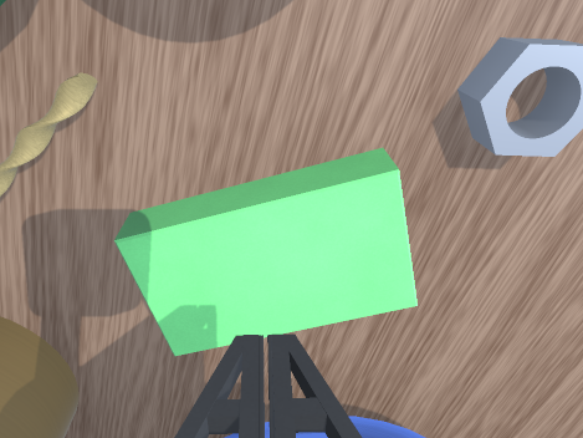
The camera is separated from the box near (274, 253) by 14.4 cm.
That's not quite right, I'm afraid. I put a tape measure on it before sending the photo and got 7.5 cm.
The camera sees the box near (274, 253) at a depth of 7.5 cm.
